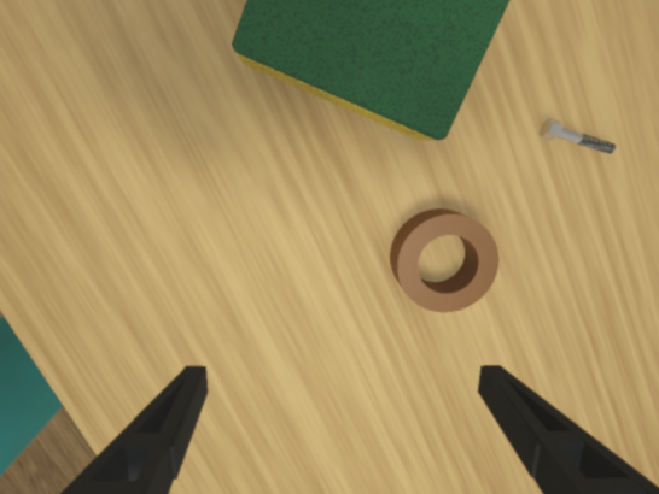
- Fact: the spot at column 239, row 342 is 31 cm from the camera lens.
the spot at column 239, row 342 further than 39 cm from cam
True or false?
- false
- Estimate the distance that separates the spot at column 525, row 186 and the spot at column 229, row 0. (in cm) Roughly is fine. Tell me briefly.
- Straight line: 23 cm.
